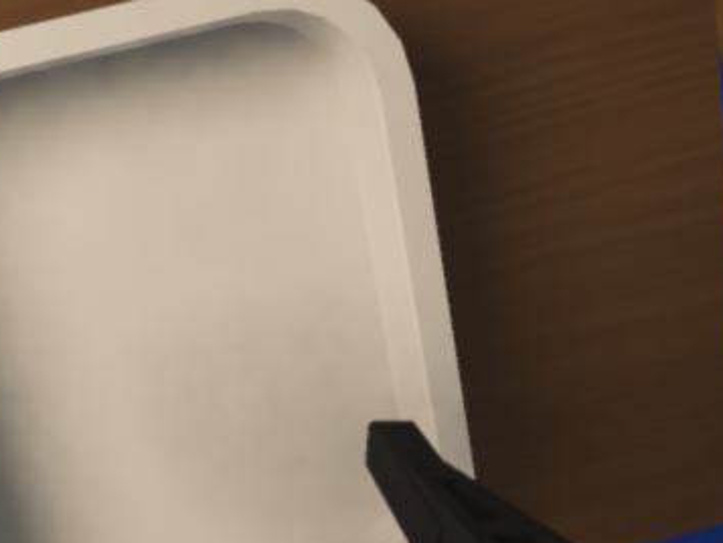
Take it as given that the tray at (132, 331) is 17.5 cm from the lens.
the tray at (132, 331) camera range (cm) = 17.5
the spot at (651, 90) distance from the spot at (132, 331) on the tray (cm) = 15.4
